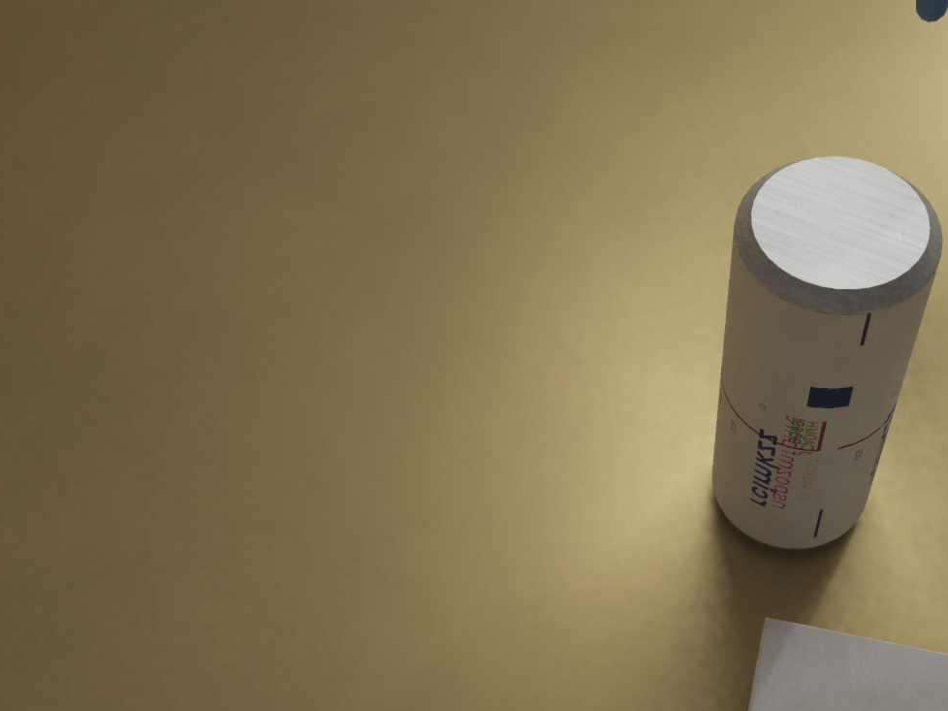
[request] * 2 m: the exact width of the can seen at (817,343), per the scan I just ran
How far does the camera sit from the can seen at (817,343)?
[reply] 12.4 inches from the camera.
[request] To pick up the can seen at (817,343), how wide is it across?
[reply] It looks closer to 2 inches, so I'd double-check that 2 m.
